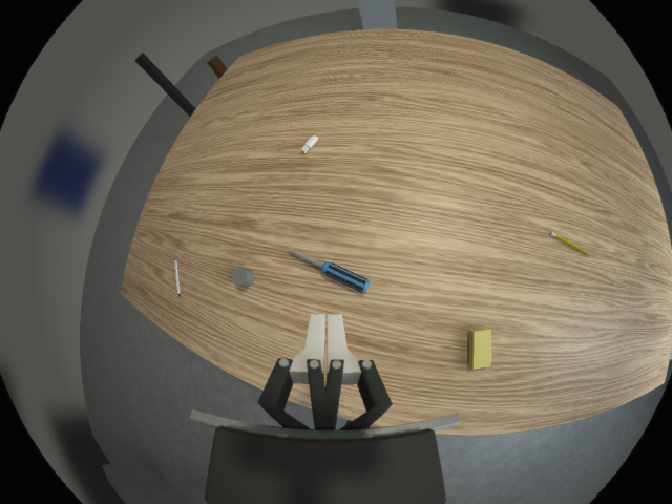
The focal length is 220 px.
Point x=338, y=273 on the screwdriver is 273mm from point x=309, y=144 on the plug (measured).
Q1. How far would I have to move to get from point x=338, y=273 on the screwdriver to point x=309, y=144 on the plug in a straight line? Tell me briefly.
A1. Straight-line distance, point x=338, y=273 on the screwdriver to point x=309, y=144 on the plug: 273mm.

